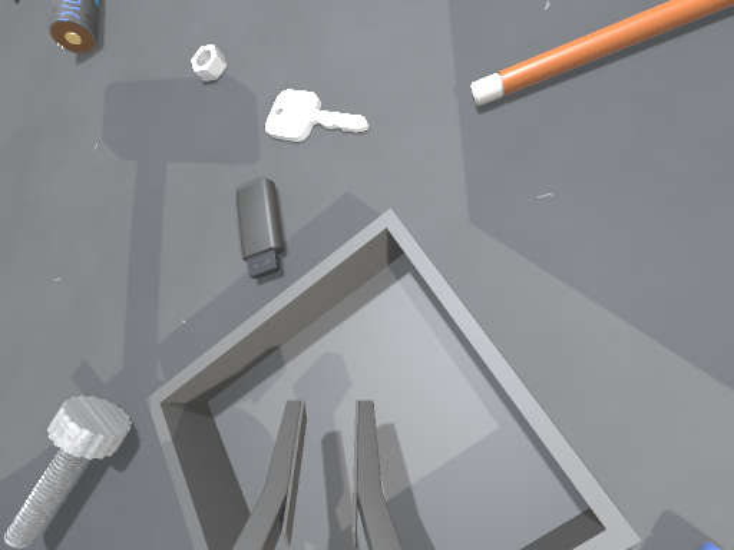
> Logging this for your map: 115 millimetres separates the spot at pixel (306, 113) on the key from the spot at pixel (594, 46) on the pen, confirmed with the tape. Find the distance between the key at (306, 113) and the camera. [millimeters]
about 192 millimetres
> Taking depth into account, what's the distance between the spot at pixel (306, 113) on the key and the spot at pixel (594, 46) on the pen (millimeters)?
115 millimetres
